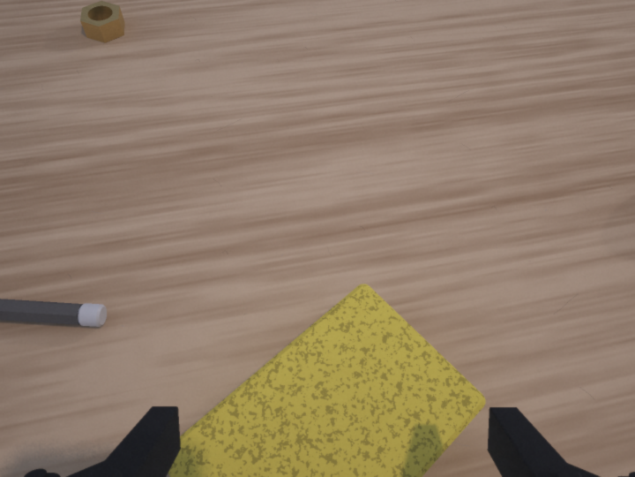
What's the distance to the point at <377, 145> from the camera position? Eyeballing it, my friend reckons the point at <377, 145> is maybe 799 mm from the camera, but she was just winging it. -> 311 mm
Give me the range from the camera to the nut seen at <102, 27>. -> 340 mm
